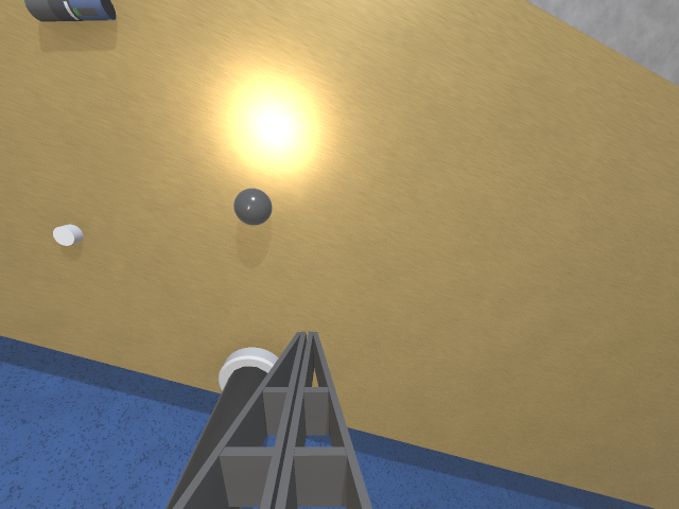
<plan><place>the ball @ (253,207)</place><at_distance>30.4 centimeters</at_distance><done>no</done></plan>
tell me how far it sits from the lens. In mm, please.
272
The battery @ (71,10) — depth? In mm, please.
235
